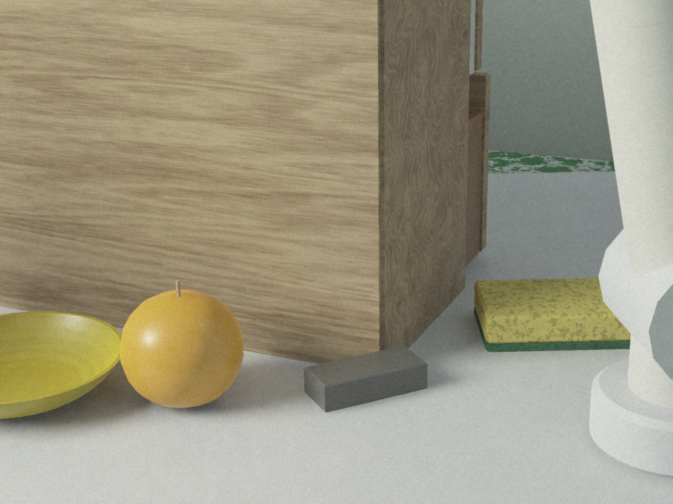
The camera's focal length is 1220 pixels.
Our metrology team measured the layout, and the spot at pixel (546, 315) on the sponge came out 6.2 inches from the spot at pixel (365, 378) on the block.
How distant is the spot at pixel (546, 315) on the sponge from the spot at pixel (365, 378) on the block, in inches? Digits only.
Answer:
6.2
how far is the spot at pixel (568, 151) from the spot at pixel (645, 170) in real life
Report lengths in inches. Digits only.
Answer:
137.1
